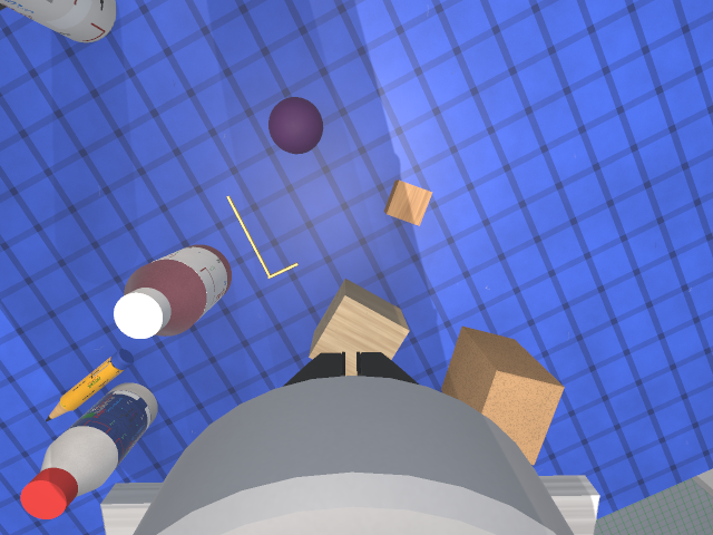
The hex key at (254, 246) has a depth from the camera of 0.378 metres.
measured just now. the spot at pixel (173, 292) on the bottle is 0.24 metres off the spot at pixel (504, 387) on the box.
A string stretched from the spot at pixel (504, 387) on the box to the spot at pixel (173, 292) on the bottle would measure 0.24 metres.
